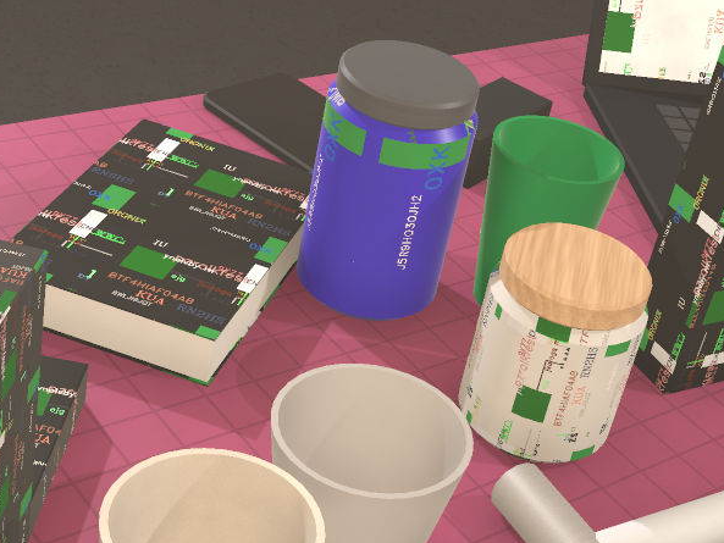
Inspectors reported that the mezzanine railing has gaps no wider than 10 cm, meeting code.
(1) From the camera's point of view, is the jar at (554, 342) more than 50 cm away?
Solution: yep
